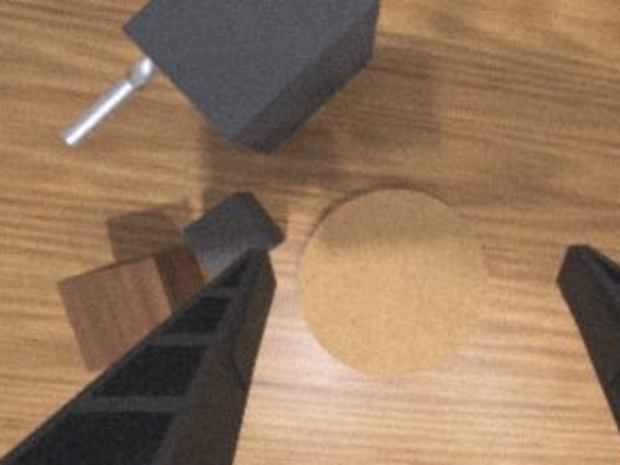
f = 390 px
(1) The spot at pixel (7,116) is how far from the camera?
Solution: ~19.2 cm
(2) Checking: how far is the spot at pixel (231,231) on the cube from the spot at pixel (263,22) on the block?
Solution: ~7.6 cm
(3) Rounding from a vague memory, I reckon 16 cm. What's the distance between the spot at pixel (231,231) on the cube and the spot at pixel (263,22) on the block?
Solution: ~7.6 cm
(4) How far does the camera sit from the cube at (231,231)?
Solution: ~16 cm
